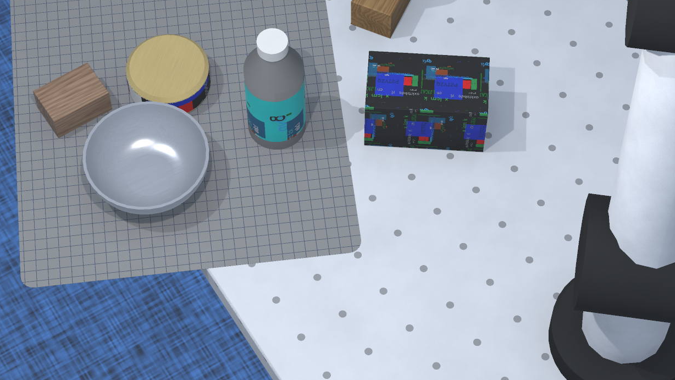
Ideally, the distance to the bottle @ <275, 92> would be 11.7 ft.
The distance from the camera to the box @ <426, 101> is 5.7 ft.
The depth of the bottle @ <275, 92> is 5.6 ft.
